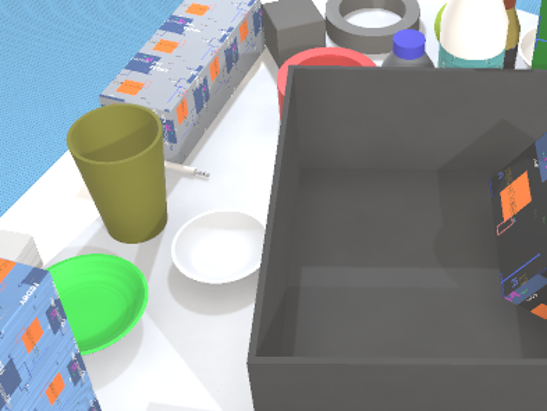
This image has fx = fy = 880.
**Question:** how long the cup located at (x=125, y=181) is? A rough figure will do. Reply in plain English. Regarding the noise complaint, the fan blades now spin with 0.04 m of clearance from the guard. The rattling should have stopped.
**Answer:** Looks like 0.12 m.

